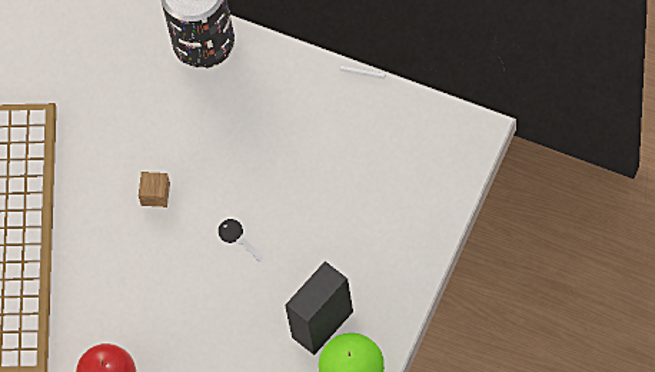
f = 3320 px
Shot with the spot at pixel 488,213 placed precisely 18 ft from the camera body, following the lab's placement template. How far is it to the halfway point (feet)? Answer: 9 ft
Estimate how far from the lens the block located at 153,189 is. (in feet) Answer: 13.9 ft
